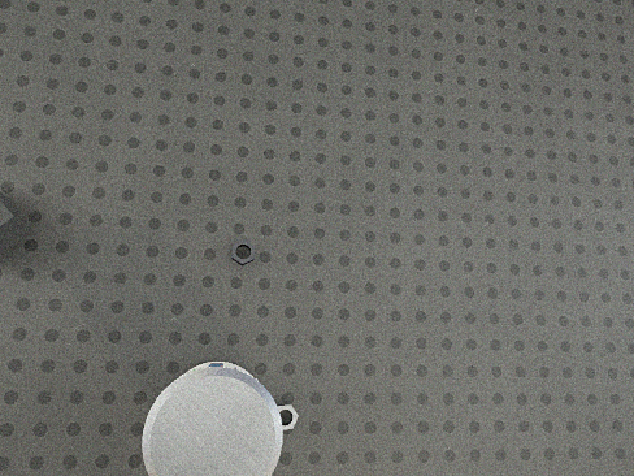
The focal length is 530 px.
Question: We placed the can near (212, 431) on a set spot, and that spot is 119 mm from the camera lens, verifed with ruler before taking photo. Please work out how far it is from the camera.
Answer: 119 mm

